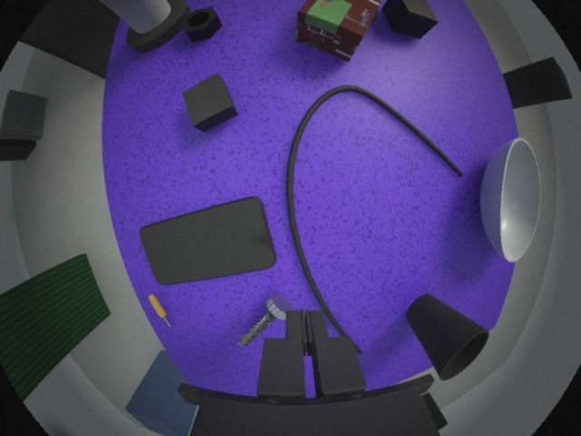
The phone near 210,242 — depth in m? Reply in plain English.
The phone near 210,242 sits about 0.178 m away.
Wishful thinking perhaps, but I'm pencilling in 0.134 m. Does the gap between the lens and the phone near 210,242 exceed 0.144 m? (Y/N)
Y
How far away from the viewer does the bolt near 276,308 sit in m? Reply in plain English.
The camera is 0.171 m from the bolt near 276,308.
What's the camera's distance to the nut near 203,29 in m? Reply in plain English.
Around 0.128 m.
